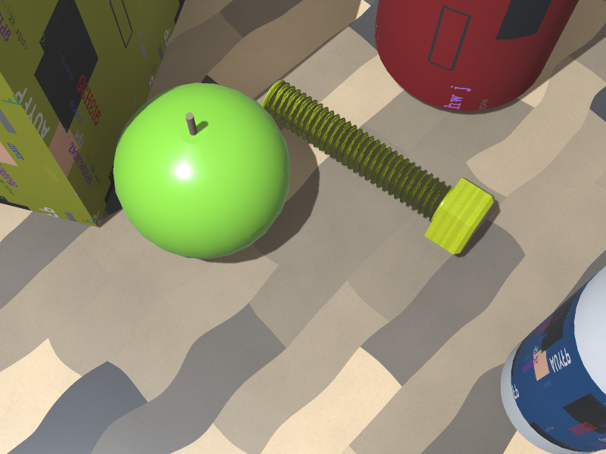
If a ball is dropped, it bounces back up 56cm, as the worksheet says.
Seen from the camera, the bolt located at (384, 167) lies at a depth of 28.8cm.
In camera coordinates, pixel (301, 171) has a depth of 30.8cm.
